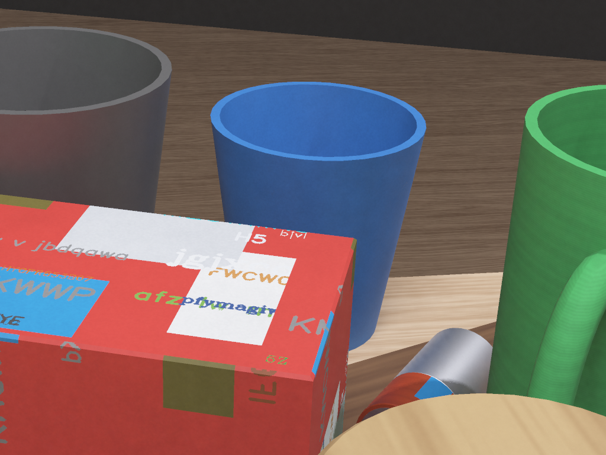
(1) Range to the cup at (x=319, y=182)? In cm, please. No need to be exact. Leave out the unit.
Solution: 36
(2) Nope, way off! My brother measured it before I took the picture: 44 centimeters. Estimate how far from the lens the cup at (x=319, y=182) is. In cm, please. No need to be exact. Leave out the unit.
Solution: 44
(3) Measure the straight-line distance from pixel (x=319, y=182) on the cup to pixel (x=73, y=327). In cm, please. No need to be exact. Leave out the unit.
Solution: 15
